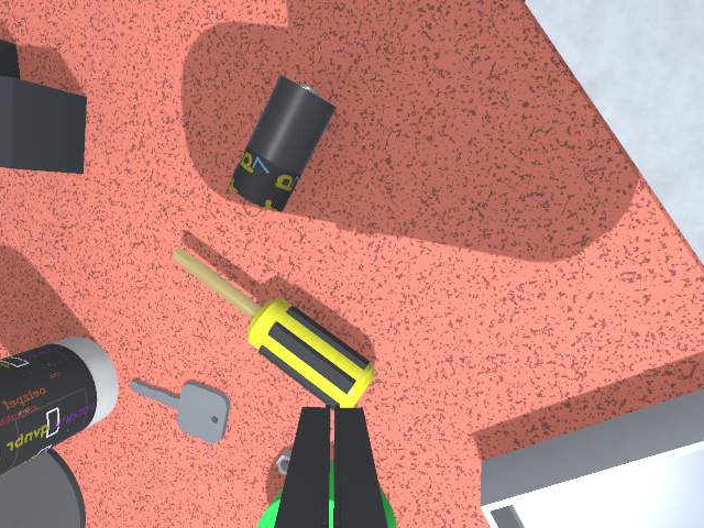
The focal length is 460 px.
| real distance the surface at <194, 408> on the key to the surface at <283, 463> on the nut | 54 mm |
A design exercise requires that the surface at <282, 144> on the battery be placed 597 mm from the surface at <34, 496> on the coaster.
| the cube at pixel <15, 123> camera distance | 202 mm |
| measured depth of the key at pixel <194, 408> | 236 mm |
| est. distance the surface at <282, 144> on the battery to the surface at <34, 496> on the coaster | 270 mm |
